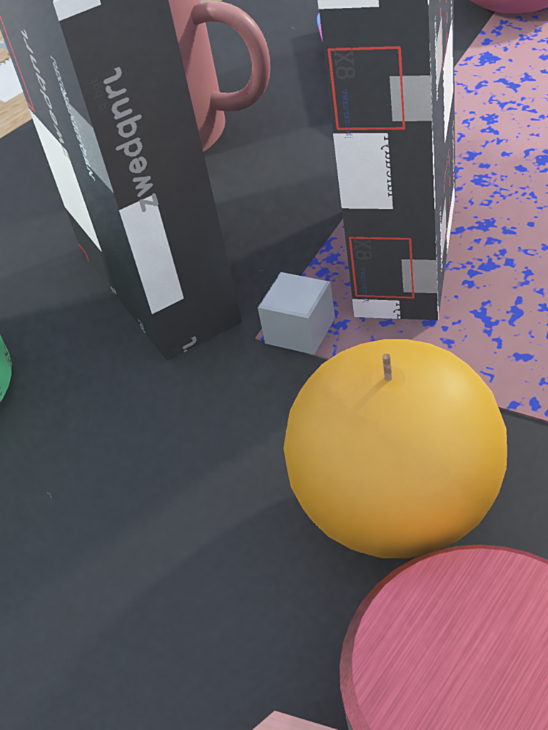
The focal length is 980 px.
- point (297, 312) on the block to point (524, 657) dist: 17.8 cm
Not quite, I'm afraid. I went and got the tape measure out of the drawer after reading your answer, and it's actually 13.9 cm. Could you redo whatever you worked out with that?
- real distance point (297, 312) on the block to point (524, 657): 13.9 cm
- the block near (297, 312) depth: 31.9 cm
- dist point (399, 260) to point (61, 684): 16.4 cm
